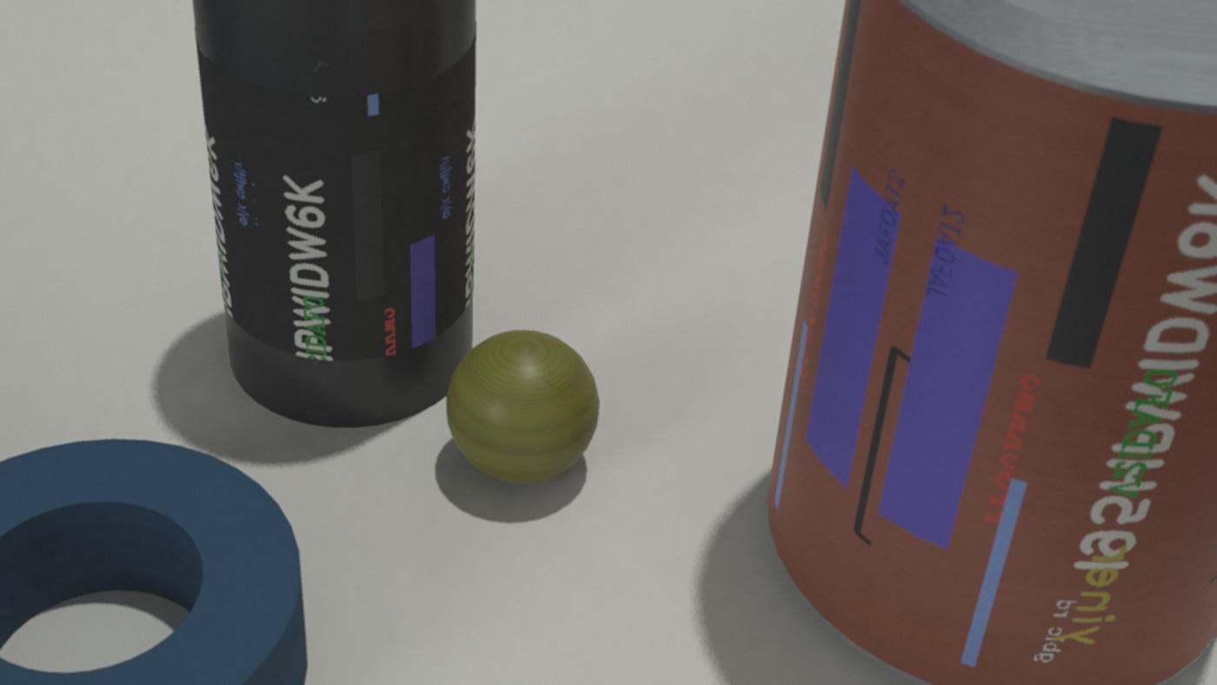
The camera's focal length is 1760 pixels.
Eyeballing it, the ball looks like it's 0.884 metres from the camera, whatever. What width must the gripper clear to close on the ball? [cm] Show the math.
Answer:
Distance from the camera ≈ 28.2 cm
Endpoints: (446, 406), (598, 406)
Apparent span = 598 − 446 = 152 px
Physical span = distance from the camera × apparent span ÷ focal length = 28.2 × 152 ÷ 1760 = 2.4 cm
